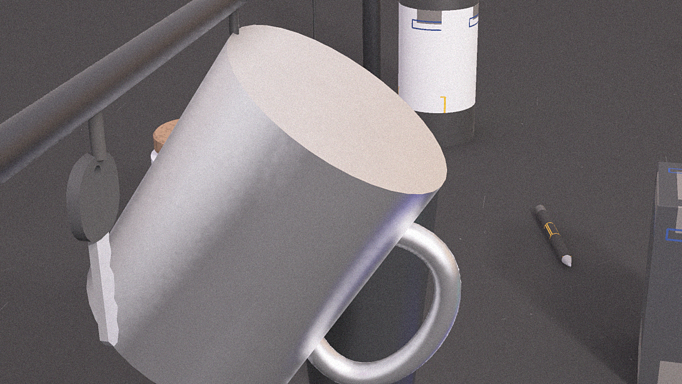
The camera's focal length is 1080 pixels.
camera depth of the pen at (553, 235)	973 mm
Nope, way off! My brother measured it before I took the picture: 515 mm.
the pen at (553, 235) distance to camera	515 mm
